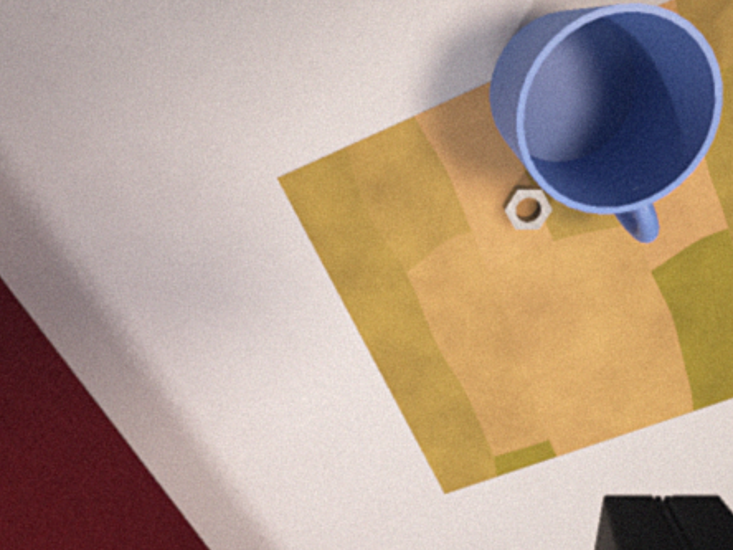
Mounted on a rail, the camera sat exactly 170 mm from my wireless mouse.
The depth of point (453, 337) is 427 mm.
